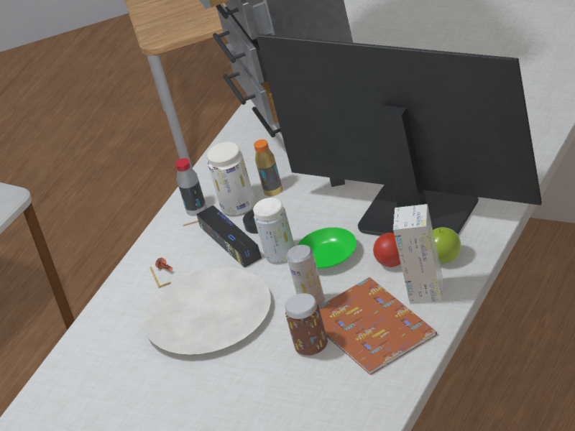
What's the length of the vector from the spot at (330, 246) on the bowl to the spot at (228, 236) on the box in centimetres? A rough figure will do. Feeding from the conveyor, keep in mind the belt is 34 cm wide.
approx. 22 cm

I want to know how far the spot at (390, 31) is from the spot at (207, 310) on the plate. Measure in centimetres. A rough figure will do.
approx. 102 cm

